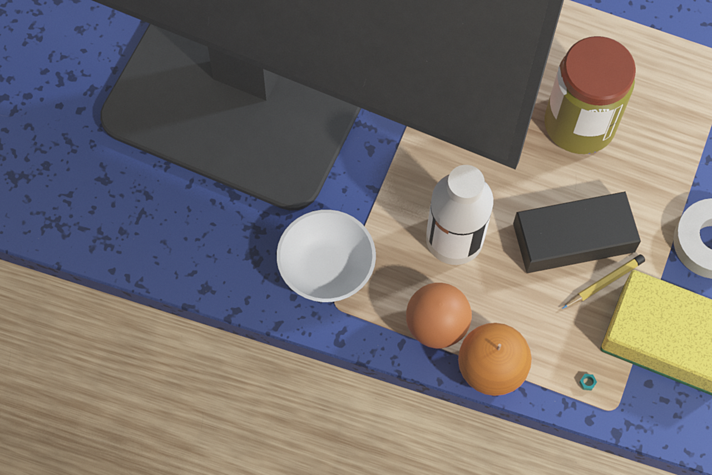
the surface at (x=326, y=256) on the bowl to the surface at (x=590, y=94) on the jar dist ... 0.9 ft
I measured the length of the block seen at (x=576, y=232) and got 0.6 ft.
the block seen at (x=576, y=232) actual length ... 0.6 ft
